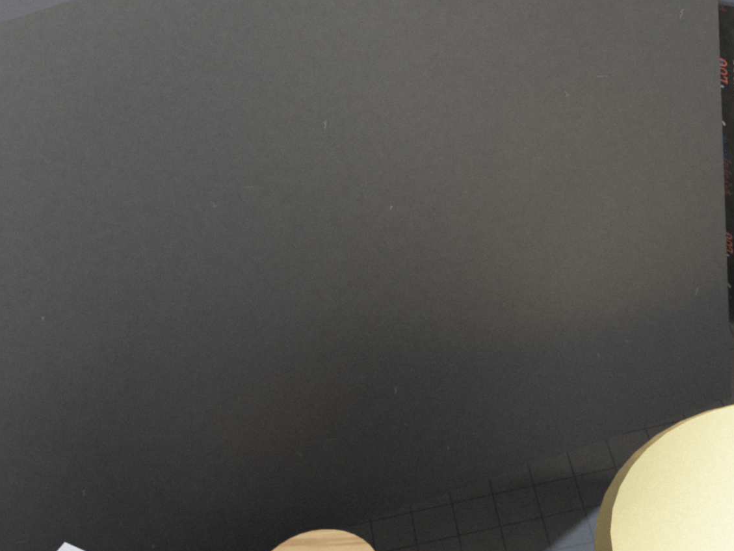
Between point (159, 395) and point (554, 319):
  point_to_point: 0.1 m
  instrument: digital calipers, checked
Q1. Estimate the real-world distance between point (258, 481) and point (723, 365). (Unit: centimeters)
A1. 13 centimeters

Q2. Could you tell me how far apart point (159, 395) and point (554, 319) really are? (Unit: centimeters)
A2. 10 centimeters

